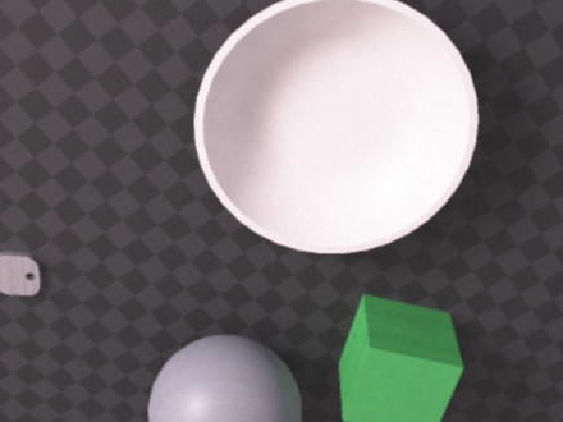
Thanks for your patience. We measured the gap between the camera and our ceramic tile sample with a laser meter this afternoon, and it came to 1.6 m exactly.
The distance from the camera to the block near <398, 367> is 0.362 m.
